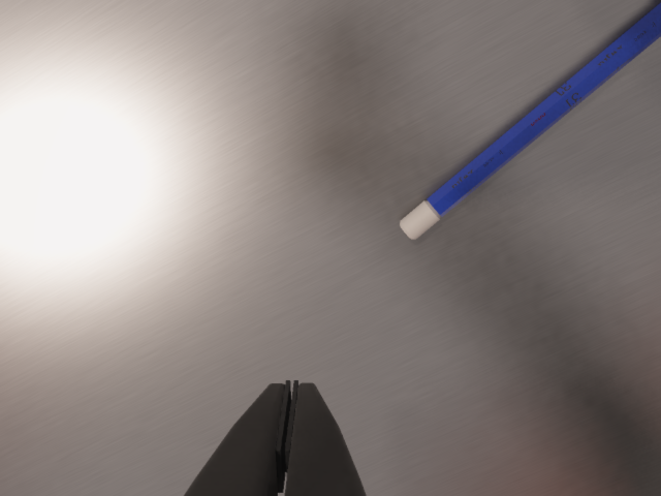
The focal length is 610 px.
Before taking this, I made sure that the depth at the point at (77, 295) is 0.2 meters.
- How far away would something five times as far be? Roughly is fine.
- 1 meter
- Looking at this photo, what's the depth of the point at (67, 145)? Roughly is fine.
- About 0.18 meters
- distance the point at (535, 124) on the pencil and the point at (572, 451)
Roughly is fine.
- About 0.12 meters
